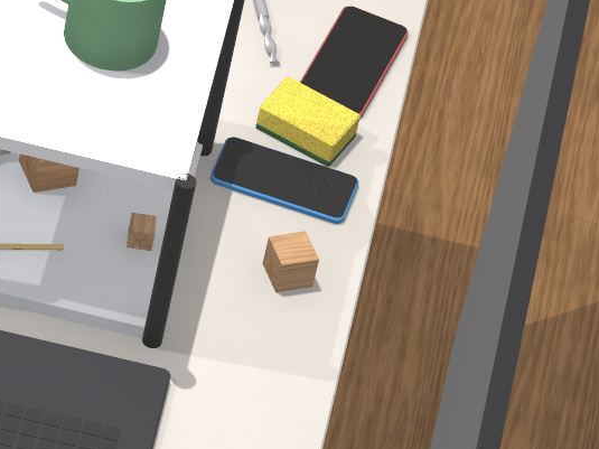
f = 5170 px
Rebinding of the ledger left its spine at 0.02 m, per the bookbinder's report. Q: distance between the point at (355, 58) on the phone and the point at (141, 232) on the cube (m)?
0.39

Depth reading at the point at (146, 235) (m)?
5.08

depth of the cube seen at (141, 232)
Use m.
5.08

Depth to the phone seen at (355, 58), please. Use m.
5.34

